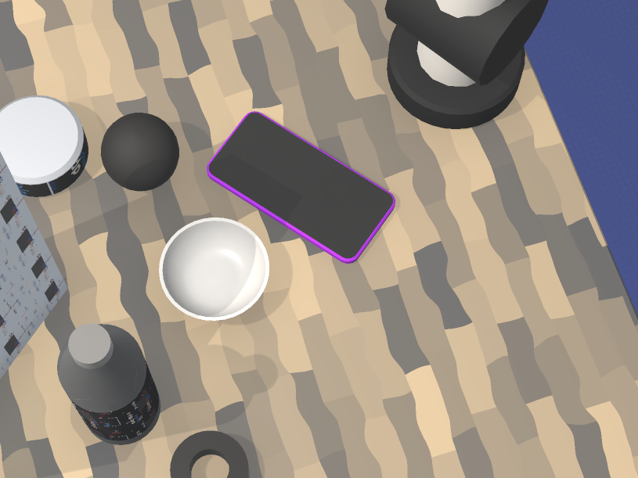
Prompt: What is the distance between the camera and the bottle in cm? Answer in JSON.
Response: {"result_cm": 97.7}

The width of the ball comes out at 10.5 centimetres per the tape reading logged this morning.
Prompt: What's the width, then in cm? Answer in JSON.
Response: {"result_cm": 10.5}

